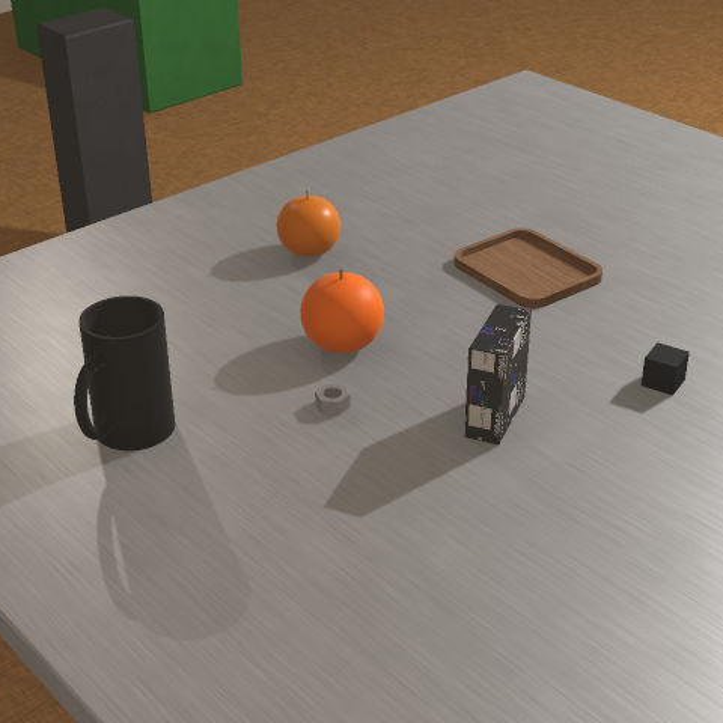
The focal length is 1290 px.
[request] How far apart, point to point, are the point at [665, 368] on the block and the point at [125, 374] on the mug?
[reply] 445 millimeters
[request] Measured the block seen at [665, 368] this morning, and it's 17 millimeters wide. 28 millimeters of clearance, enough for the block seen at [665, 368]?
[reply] yes
